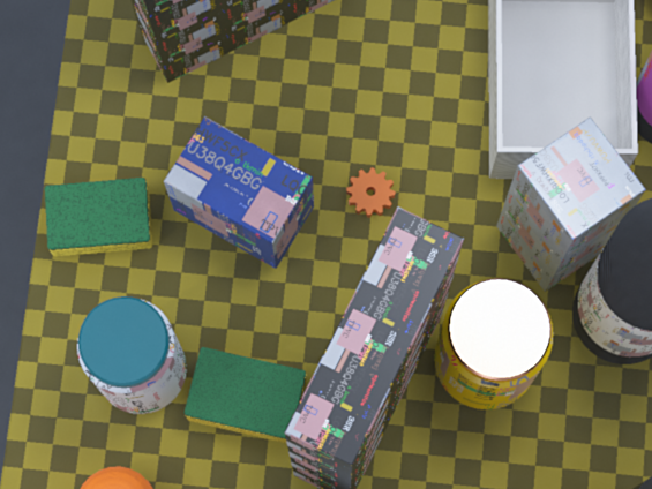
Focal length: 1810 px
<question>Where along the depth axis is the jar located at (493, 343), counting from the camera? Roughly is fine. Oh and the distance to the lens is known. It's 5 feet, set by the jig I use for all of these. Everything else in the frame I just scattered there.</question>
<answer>5 feet</answer>
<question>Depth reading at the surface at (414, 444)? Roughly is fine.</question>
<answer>5 feet</answer>
